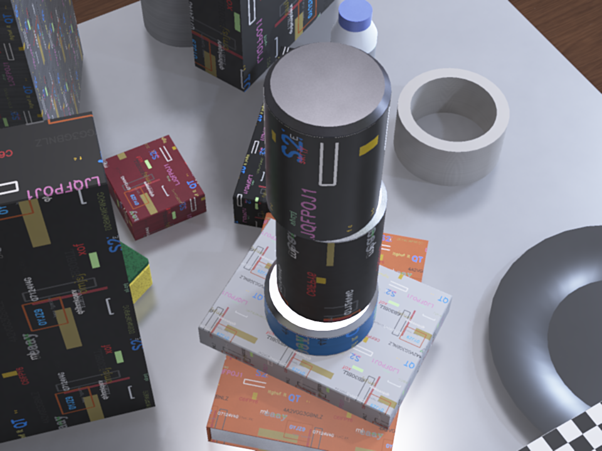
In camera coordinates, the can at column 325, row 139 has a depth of 24.3 inches.
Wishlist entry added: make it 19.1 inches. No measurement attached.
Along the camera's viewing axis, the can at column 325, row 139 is 24.3 inches out.
